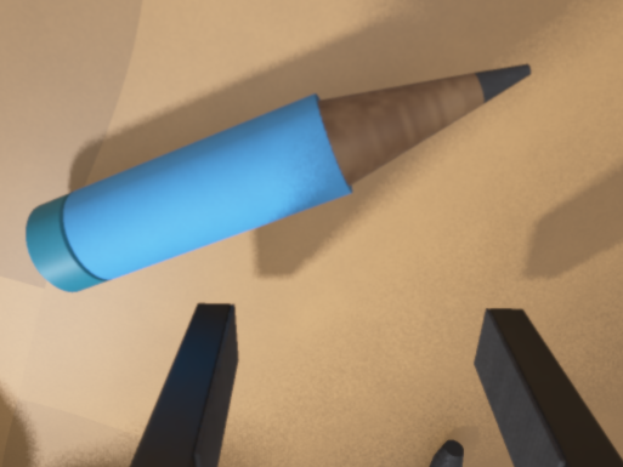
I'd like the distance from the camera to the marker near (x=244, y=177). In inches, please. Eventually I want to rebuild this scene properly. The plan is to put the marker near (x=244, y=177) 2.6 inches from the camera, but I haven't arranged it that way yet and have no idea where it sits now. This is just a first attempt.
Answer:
3.3 inches.
